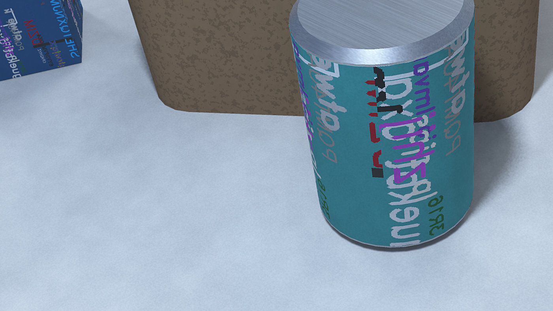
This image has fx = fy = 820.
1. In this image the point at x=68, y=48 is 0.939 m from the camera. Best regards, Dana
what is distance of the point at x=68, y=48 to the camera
0.939 m
